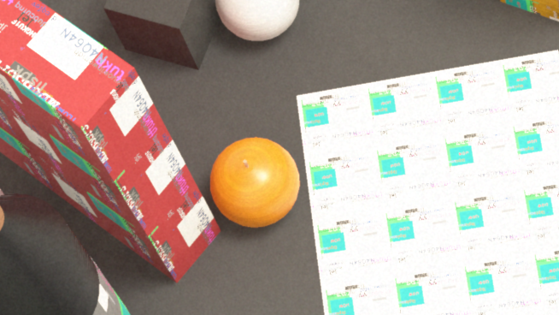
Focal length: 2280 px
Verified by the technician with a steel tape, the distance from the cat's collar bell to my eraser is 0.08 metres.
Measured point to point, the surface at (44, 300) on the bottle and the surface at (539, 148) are 0.44 metres apart.
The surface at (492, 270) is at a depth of 1.73 metres.
